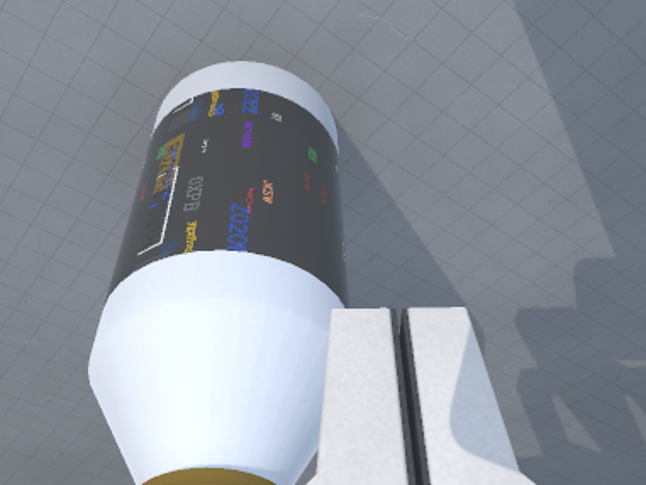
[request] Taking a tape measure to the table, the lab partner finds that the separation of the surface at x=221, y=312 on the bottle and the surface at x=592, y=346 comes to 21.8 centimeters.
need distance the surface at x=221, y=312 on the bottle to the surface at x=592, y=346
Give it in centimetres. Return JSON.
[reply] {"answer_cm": 21.8}
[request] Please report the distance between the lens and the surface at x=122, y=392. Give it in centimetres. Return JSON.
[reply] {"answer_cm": 13}
